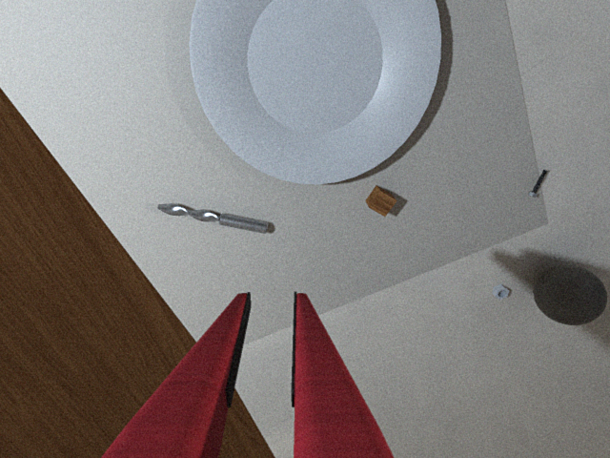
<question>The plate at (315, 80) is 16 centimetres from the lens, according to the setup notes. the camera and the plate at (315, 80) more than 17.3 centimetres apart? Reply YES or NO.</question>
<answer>NO</answer>
